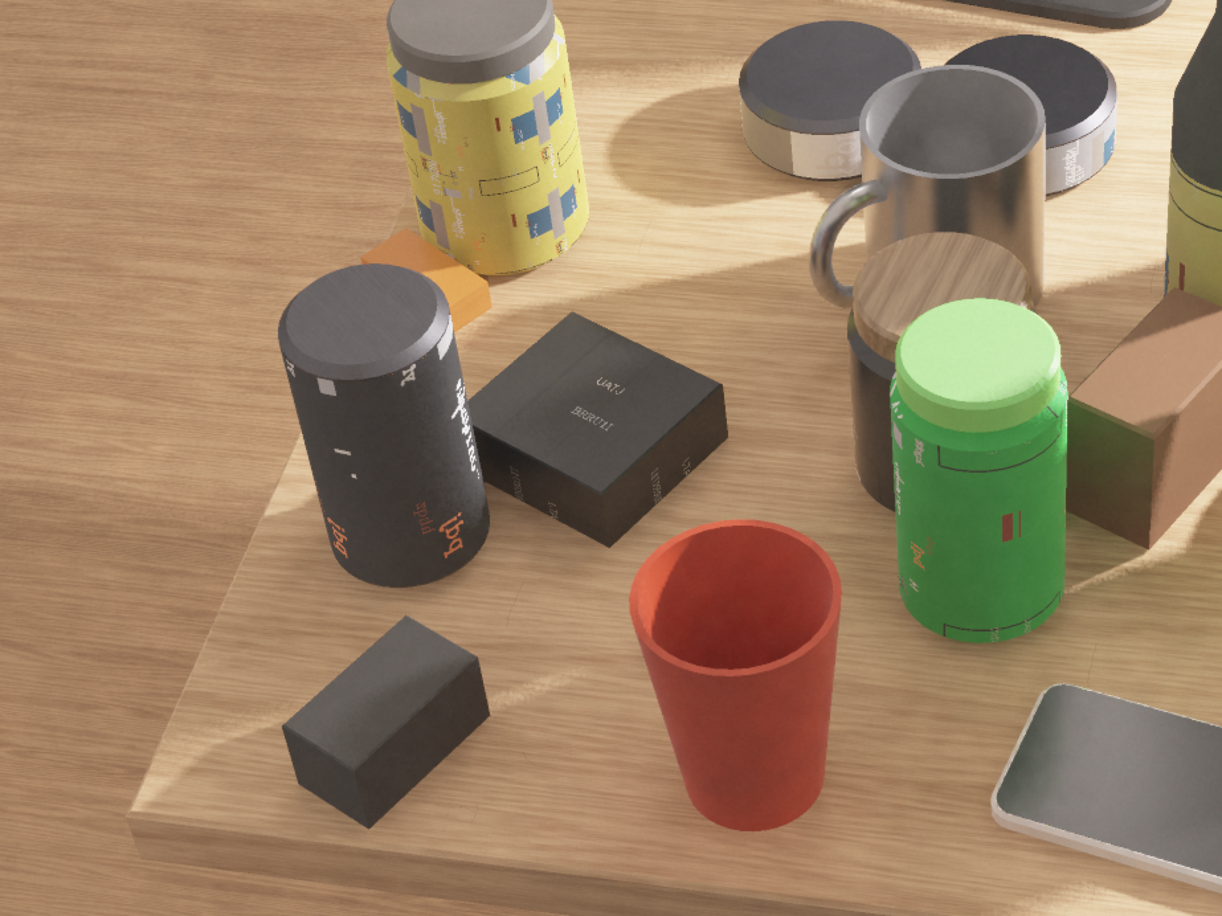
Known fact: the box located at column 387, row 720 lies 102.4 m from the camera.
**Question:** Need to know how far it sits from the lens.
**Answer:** About 102.4 centimeters, going by the photo. Is 102.4 m a typo?

